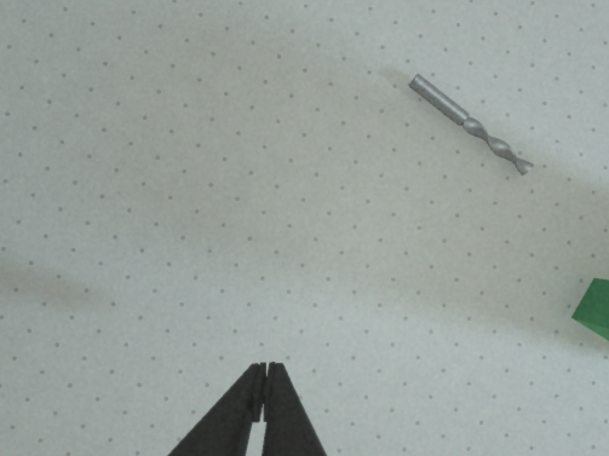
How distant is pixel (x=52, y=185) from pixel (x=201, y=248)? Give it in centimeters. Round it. The Euclidean distance from pixel (x=201, y=248) to pixel (x=52, y=185) measures 7cm.
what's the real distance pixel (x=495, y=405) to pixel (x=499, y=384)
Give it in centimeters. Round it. The straight-line distance between pixel (x=495, y=405) and pixel (x=499, y=384) is 1cm.
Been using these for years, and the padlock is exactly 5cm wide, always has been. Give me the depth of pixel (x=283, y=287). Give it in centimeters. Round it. Along the camera's viewing axis, pixel (x=283, y=287) is 15cm out.
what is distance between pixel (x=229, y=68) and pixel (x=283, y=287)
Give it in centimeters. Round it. The Euclidean distance from pixel (x=229, y=68) to pixel (x=283, y=287) measures 10cm.
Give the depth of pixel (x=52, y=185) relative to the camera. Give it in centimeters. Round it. Measured from the camera, pixel (x=52, y=185) is 15cm away.
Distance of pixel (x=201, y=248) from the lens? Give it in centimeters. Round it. Pixel (x=201, y=248) has a depth from the camera of 15cm.
